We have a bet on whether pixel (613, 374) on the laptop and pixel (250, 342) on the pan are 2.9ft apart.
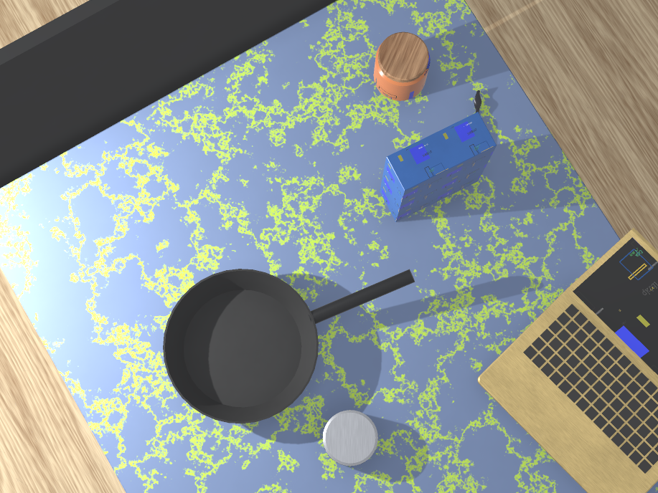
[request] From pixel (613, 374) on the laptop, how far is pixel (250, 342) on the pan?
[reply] 1.9ft
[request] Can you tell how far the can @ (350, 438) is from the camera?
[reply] 6ft
